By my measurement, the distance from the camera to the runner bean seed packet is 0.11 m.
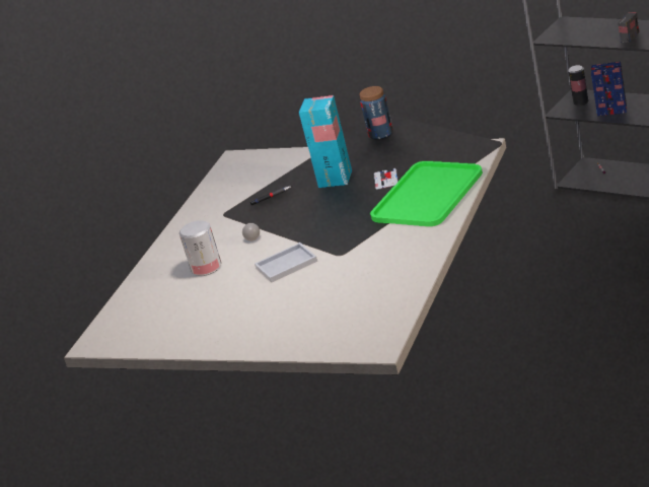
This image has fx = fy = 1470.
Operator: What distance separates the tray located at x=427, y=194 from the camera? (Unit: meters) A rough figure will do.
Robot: 3.5
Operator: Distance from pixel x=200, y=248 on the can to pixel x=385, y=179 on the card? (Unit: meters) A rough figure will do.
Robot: 0.5
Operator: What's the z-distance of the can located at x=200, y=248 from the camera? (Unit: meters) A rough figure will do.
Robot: 3.4
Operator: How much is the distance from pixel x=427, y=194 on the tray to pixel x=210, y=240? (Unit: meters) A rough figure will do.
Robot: 0.5
